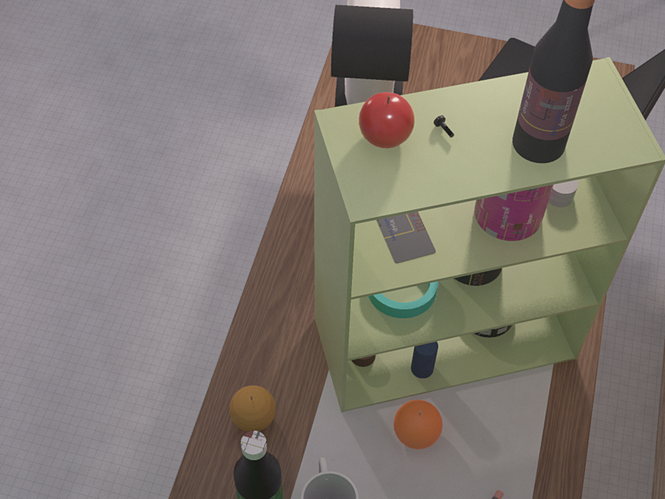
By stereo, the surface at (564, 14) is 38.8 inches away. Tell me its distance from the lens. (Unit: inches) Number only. 38.8
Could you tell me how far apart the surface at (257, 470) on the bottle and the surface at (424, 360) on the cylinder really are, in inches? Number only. 13.1
